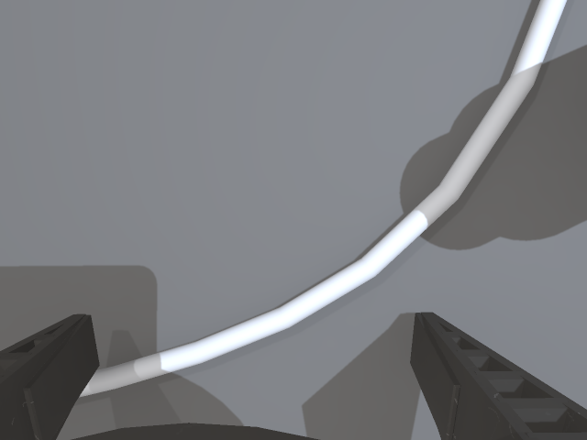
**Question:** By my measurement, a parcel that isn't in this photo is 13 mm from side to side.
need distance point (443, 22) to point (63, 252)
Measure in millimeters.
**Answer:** 131

